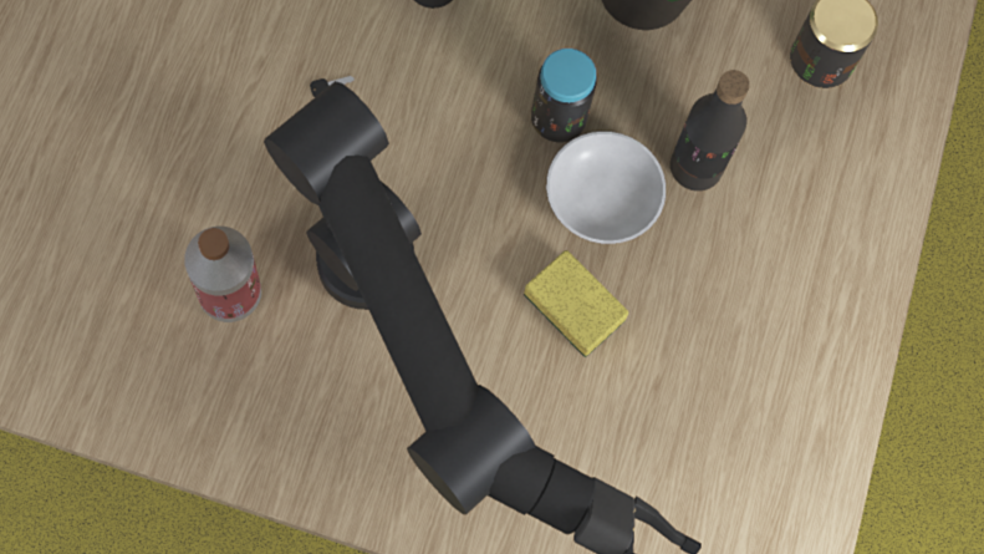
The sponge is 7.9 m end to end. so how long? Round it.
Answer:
It looks closer to 0.1 m, so I'd double-check that 7.9 m.
